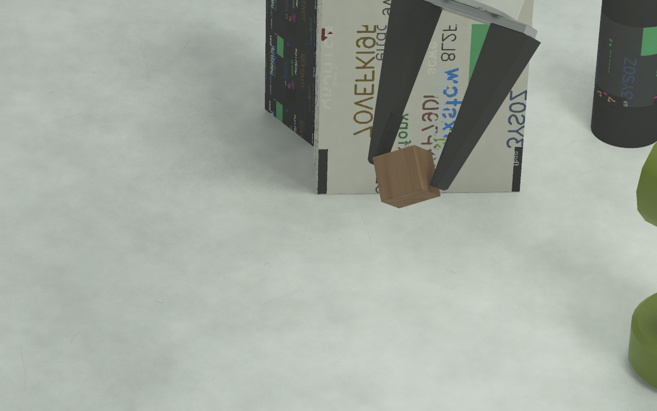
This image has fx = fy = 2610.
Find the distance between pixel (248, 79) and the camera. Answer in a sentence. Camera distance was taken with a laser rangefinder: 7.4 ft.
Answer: The distance between the lens and pixel (248, 79) is 7.4 ft.
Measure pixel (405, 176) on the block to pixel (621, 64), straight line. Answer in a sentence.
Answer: The straight-line distance between pixel (405, 176) on the block and pixel (621, 64) is 2.1 ft.
